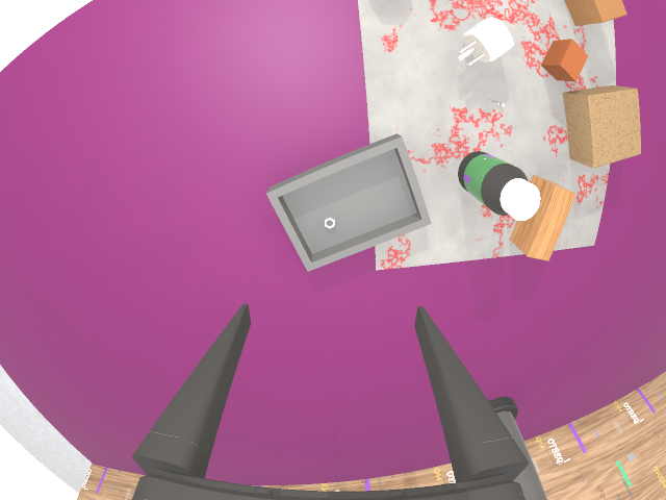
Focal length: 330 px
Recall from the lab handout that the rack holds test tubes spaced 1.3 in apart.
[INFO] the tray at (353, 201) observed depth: 11.8 in
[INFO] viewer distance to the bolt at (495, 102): 10.1 in
